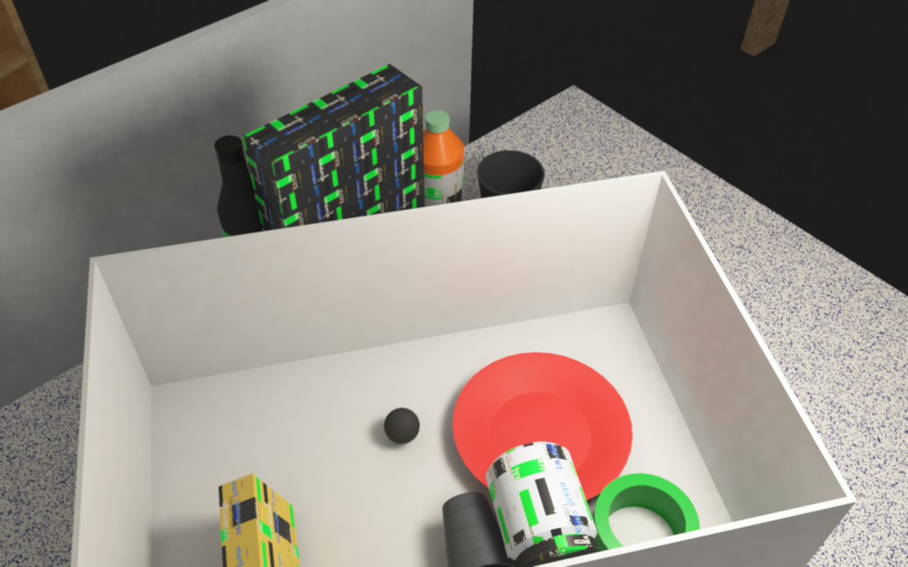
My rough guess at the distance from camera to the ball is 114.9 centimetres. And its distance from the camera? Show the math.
Real span ~ 3.8 cm
Edges: (389, 438), (414, 413)
Span in pixels = sqrt((414 - 389)**2 + (438 - 413)**2) = 35 px
Focal length ~ 860 px
Distance from the camera = focal length * real span / span in pixels = 860 * 3.8 / 35 = 93.4 cm
